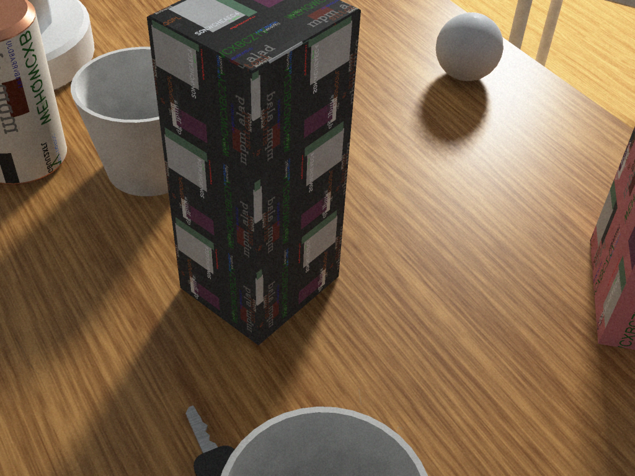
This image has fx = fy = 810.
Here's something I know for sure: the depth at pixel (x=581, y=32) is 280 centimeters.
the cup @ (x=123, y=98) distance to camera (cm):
73.3
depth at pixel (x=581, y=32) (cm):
280
